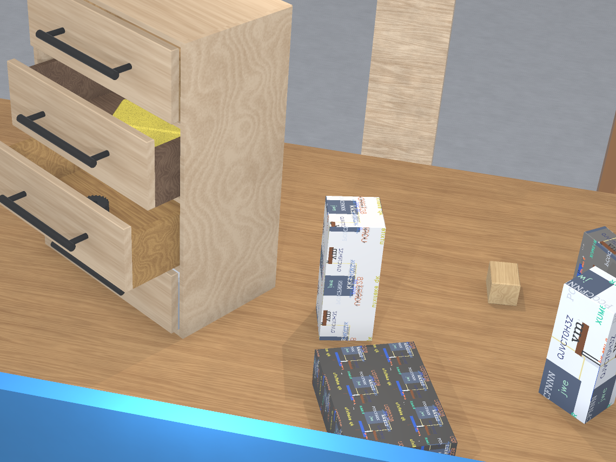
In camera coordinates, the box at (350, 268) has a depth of 1.53 m.
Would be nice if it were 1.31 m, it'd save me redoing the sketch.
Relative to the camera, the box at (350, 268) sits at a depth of 1.53 m.
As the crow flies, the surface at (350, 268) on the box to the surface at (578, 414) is 0.35 m.
